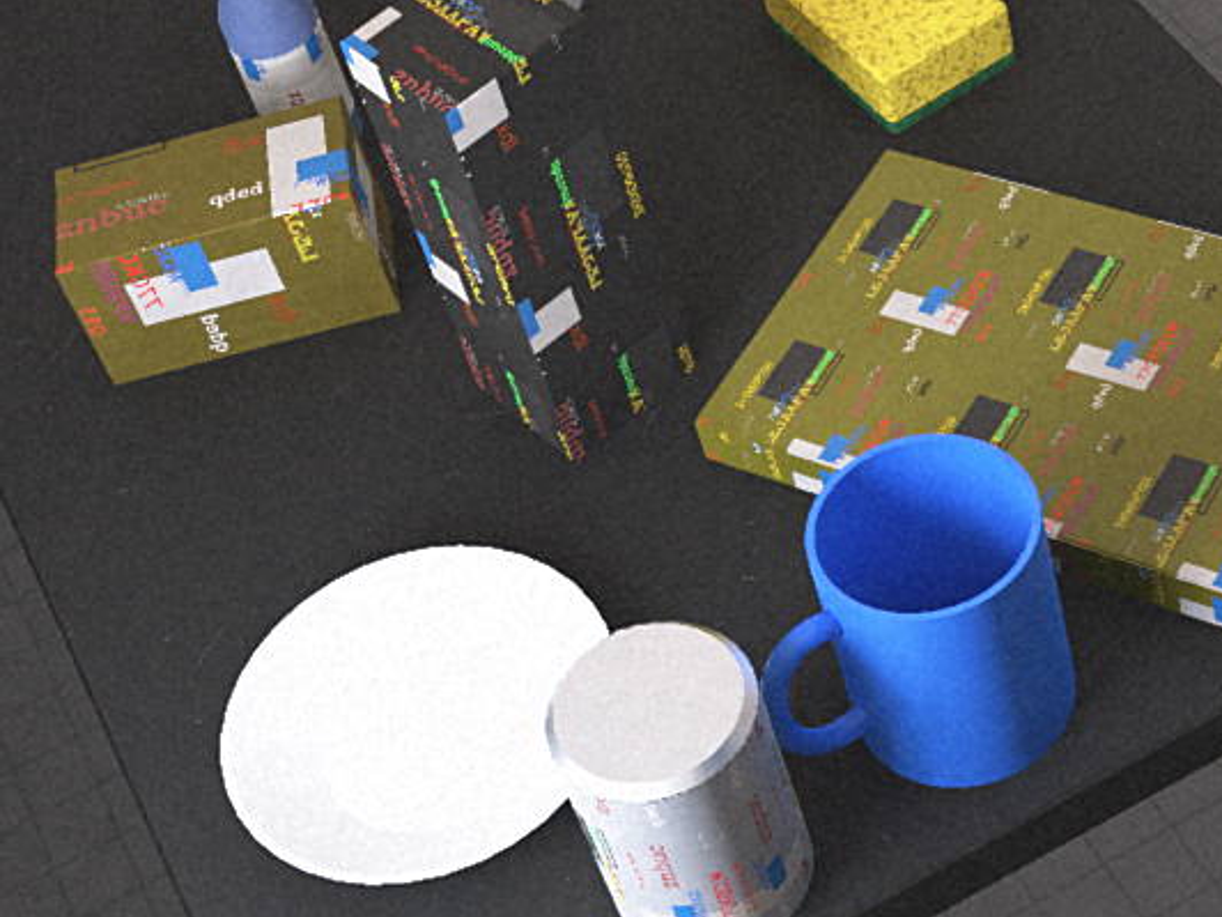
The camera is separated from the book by 47 inches.
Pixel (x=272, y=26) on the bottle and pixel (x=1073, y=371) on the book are 16 inches apart.
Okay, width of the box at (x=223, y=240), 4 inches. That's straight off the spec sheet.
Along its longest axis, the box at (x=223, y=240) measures 6 inches.
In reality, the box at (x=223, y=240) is 4 inches wide.
